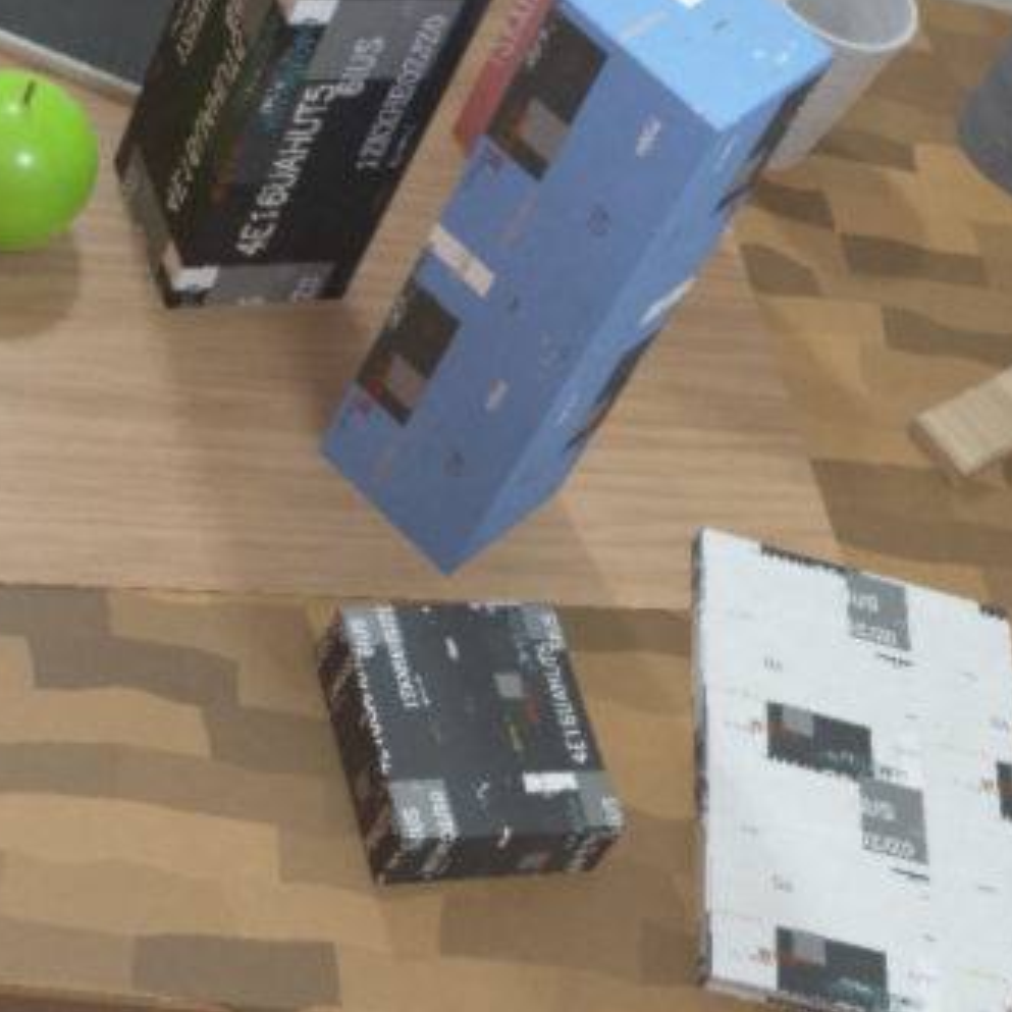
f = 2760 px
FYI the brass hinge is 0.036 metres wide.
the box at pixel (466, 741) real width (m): 0.083
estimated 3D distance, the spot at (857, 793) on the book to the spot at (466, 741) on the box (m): 0.153
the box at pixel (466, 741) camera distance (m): 0.877
